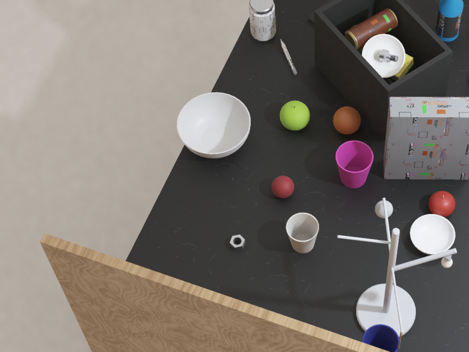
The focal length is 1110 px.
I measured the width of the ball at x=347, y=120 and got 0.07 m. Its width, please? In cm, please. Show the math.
True span ~ 7.0 cm (your figure)
There's nothing to calculate: the width is 7.0 cm.
